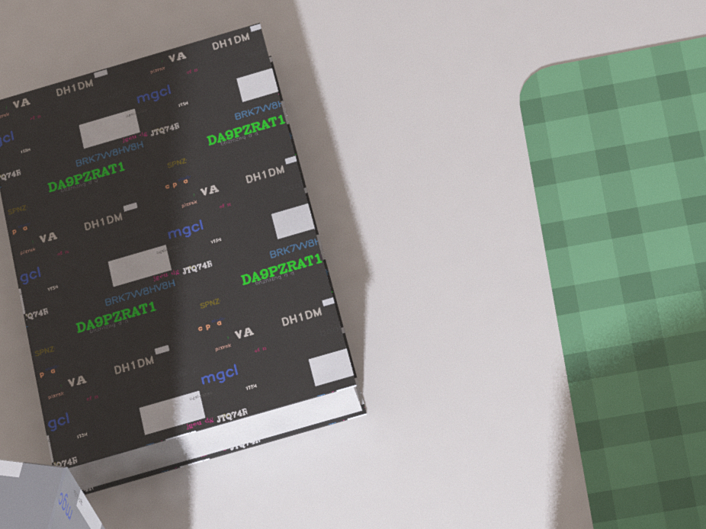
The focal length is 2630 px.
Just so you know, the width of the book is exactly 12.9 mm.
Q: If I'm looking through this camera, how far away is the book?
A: 110.3 cm
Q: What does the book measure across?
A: 12.9 mm can't be right. It looks like about 12.9 cm.
